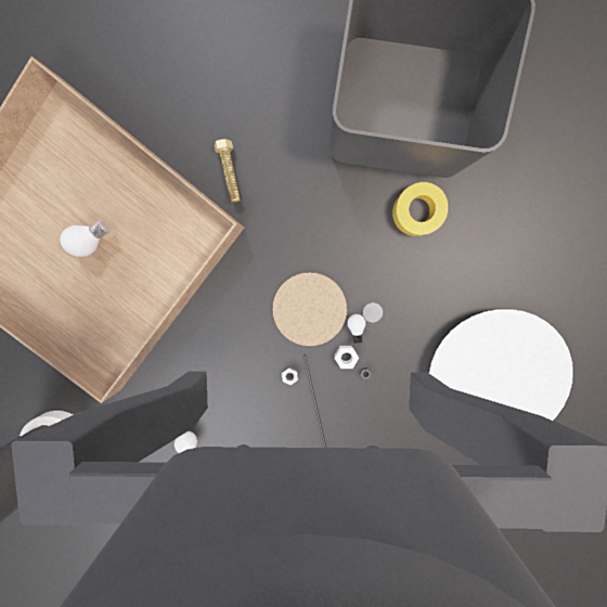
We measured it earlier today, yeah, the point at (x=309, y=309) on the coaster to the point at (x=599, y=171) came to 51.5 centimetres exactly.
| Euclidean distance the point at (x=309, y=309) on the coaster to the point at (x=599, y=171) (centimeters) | 51.5 |
